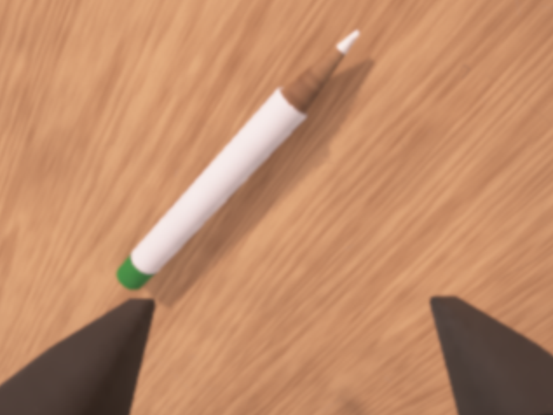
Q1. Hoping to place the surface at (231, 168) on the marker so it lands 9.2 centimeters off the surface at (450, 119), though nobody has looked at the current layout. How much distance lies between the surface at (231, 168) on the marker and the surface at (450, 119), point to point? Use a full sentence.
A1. The Euclidean distance from the surface at (231, 168) on the marker to the surface at (450, 119) measures 8.2 centimeters.

